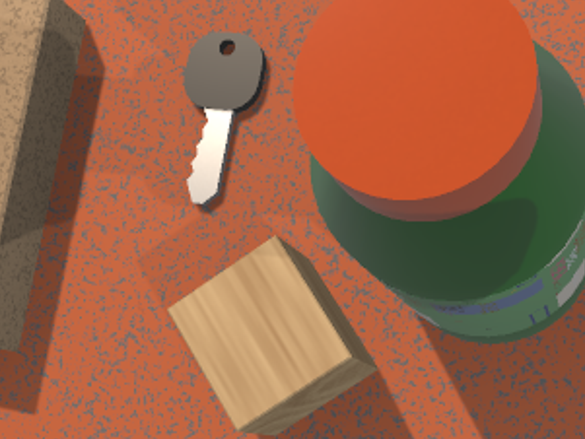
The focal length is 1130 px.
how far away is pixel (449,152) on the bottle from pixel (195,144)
13.7 centimetres
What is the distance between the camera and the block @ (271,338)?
22.3 centimetres
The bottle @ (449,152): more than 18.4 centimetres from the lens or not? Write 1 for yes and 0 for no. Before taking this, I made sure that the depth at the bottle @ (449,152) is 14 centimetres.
0
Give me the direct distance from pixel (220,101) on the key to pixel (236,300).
5.9 centimetres
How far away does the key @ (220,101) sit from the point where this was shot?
26.9 centimetres
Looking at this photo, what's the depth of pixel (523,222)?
16.1 centimetres
